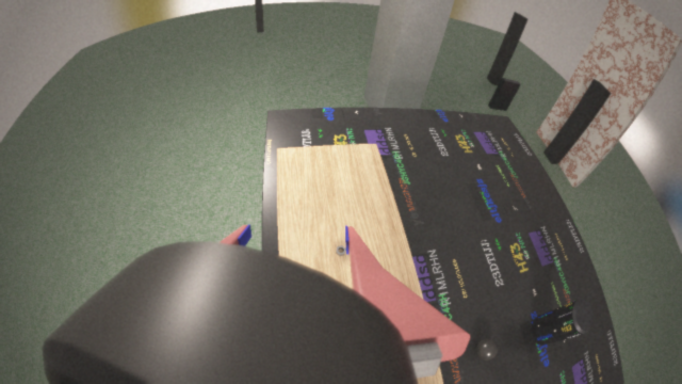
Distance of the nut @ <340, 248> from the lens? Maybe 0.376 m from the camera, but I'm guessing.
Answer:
0.456 m.
